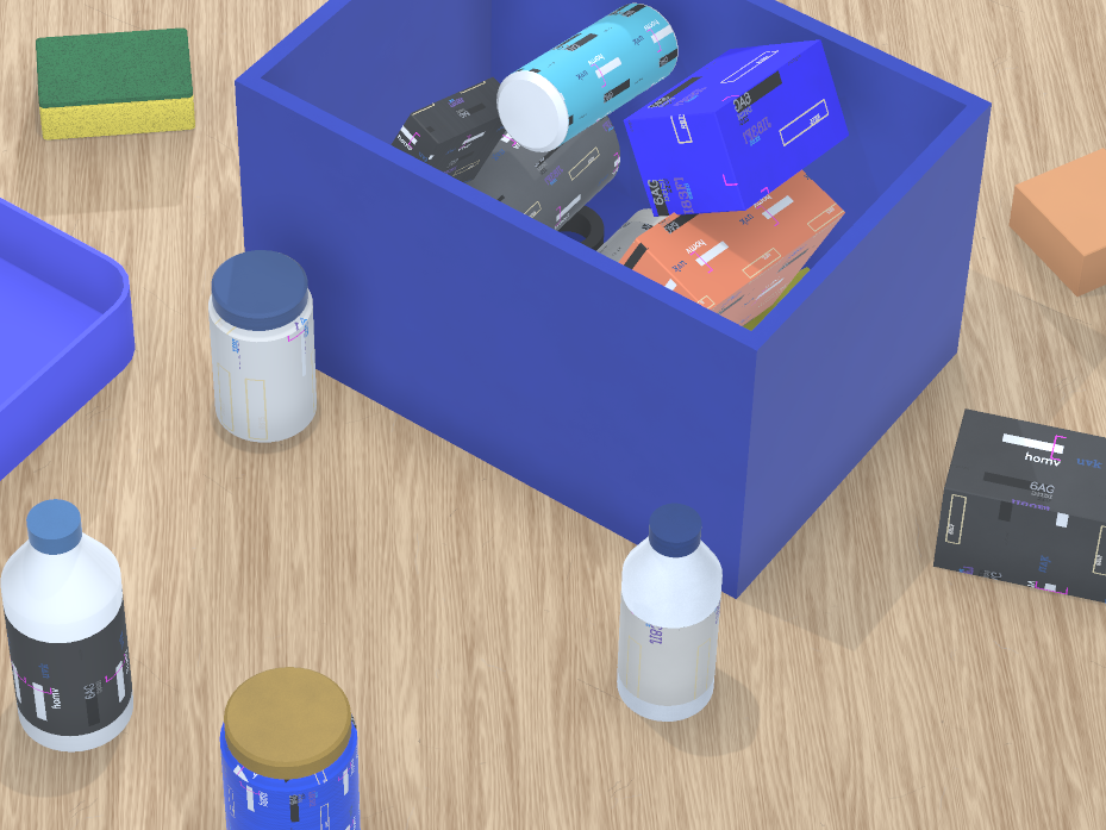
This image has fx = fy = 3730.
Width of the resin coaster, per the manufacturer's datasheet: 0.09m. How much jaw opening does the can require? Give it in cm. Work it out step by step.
Distance ≈ 231.0 cm
Edges: (566, 42), (610, 113)
Span in the image = √((610 - 566)² + (113 - 42)²) = 84 px
Physical span = distance · span in the image / focal length = 231.0 · 84 / 3730 = 5.2 cm
